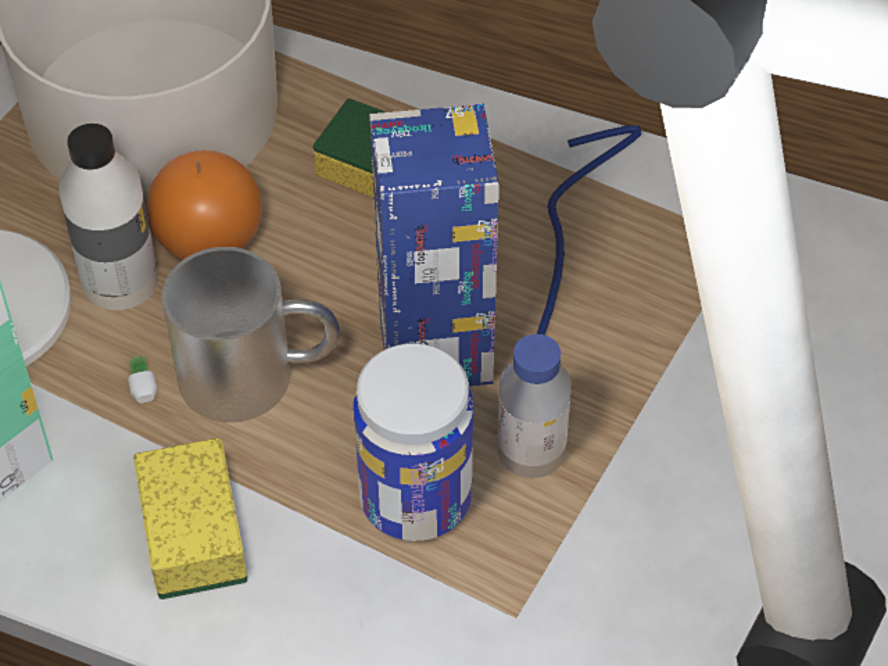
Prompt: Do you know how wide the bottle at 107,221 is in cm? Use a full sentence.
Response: The bottle at 107,221 measures 5 cm across.

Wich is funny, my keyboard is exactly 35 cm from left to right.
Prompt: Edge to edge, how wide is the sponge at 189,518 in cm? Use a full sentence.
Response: The sponge at 189,518 has a width of 6 cm.

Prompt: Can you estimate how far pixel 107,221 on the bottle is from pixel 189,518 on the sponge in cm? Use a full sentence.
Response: A string stretched from pixel 189,518 on the sponge to pixel 107,221 on the bottle would measure 22 cm.

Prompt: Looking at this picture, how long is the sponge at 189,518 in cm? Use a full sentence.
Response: The true length of the sponge at 189,518, not its pixel size, is 10 cm.

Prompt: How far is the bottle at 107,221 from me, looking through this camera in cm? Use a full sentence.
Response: The camera sees the bottle at 107,221 at a depth of 133 cm.

